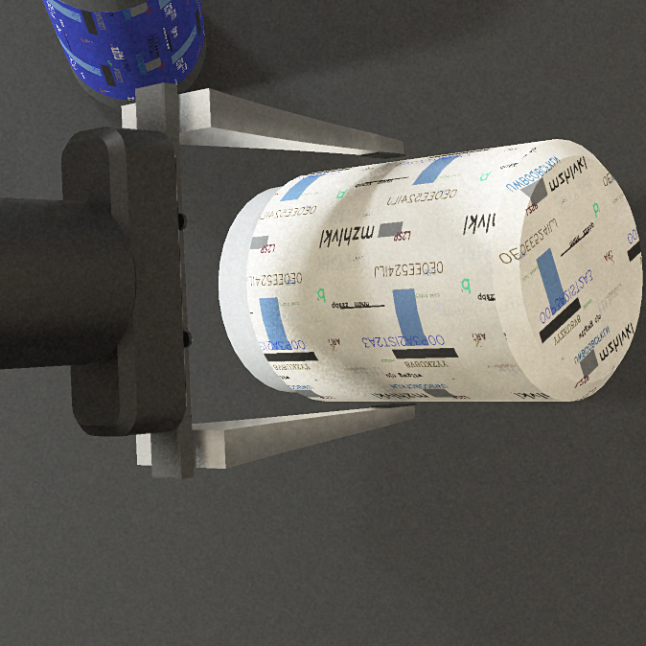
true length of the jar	15 centimeters
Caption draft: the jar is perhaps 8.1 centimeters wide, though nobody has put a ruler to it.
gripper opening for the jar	8.3 centimeters
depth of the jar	47.6 centimeters
